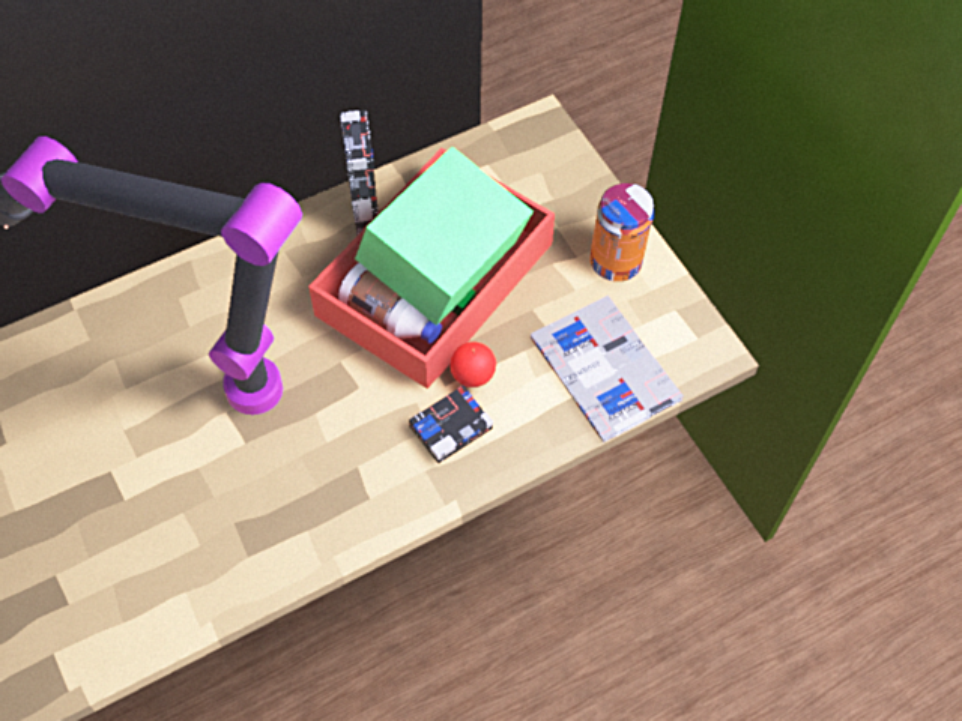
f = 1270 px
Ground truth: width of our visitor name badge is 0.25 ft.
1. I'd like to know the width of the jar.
0.2 ft.
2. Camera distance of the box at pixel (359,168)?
5.6 ft.
